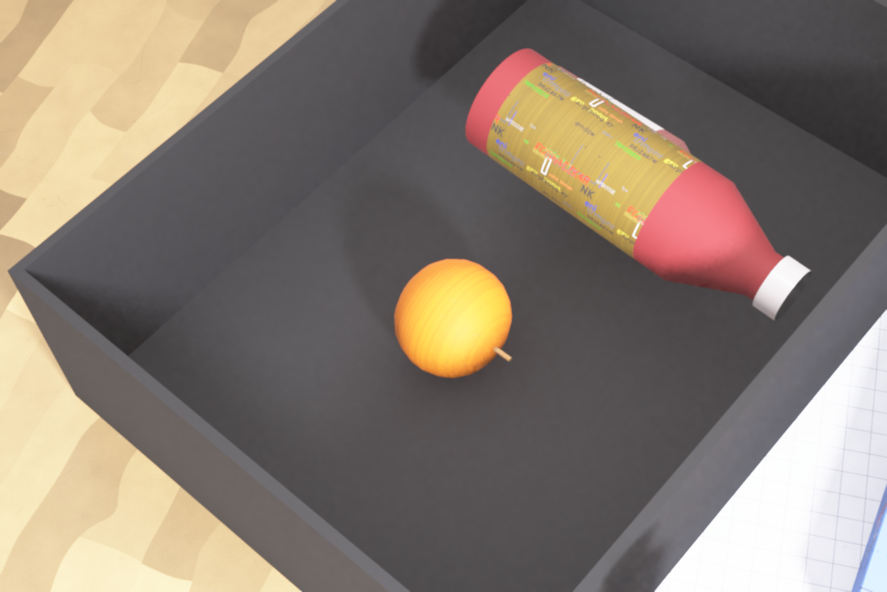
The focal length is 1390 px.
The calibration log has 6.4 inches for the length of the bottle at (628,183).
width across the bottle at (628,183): 2 inches
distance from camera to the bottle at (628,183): 22.9 inches
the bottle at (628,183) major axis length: 6.4 inches
